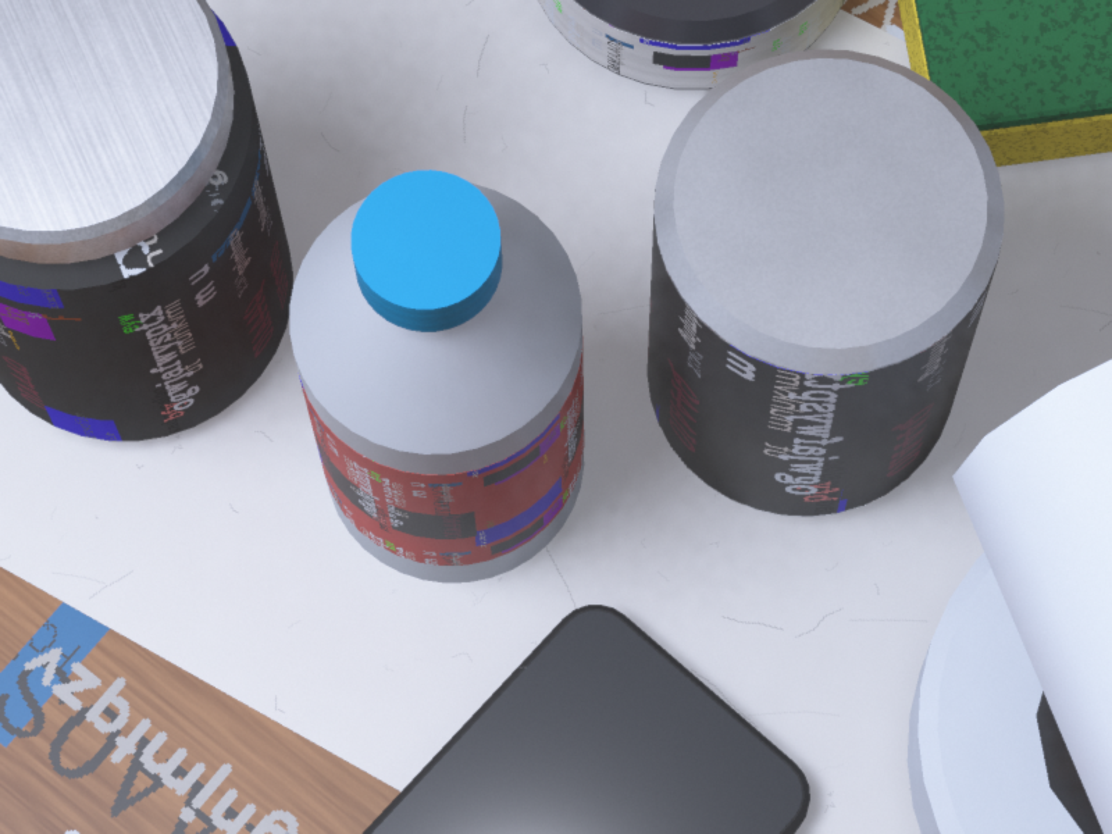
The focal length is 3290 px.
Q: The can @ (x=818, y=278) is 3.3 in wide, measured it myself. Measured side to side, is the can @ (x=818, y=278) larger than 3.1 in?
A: yes
